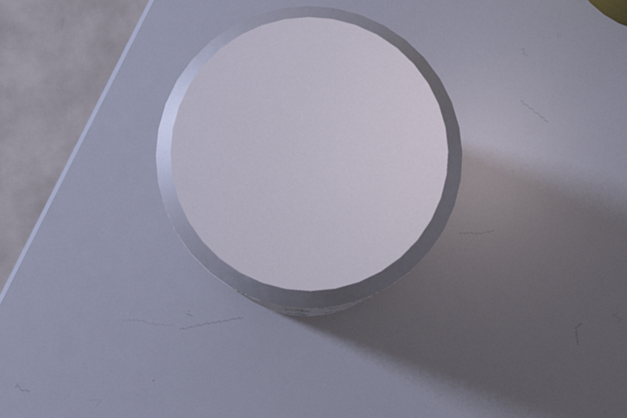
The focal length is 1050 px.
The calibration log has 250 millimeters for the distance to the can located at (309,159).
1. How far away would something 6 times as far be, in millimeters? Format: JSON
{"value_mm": 1500}
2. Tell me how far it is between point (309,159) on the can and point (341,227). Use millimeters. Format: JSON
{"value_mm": 18}
